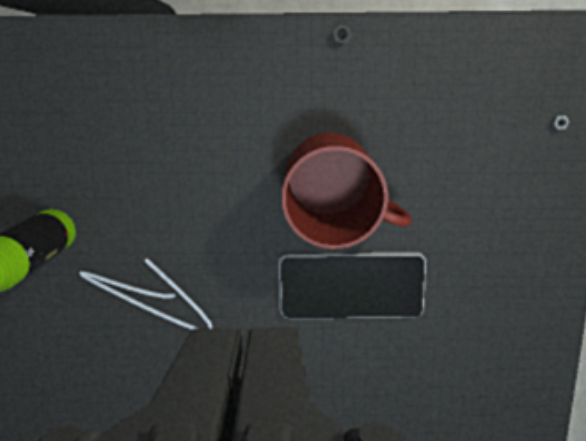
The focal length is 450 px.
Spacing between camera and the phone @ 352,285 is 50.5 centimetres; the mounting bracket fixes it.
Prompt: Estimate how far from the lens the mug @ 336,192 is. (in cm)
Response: 47.7

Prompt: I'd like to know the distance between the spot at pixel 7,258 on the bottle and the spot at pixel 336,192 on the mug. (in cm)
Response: 31.3

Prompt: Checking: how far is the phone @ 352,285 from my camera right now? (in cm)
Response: 50.5

